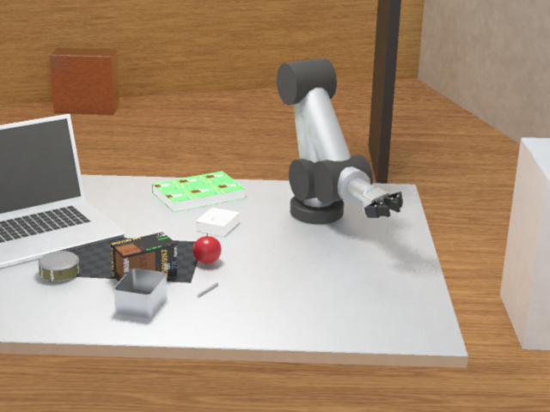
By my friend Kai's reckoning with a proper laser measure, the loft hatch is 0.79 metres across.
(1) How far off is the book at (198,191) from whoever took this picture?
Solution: Approximately 2.39 metres.
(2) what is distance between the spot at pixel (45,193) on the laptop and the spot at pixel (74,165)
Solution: Approximately 0.1 metres.
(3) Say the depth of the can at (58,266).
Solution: Approximately 1.97 metres.
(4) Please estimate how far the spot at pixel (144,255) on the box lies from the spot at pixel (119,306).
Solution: Approximately 0.14 metres.
